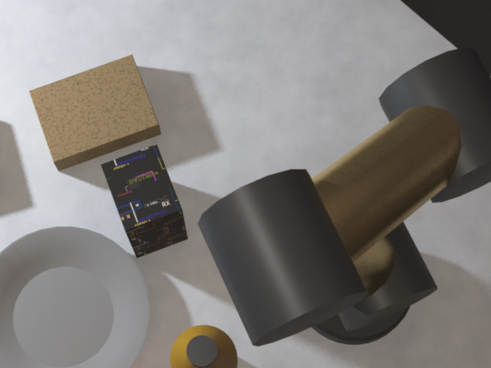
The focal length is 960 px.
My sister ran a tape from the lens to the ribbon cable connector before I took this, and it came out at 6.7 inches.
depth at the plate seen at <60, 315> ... 44.4 inches
